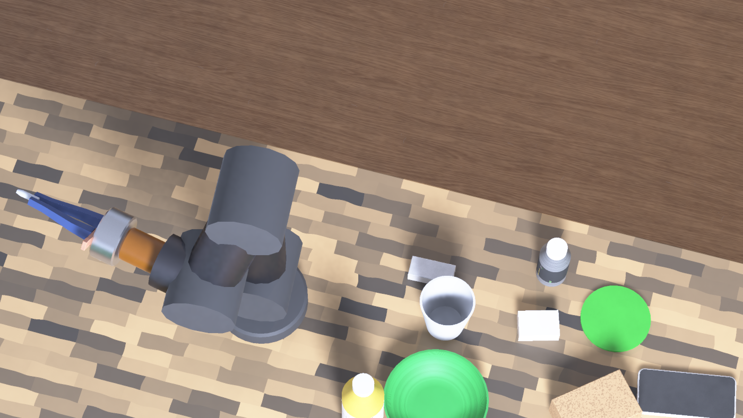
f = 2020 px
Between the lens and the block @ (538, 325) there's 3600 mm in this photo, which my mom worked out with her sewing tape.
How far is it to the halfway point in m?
1.8 m

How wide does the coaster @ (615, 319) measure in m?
0.13 m

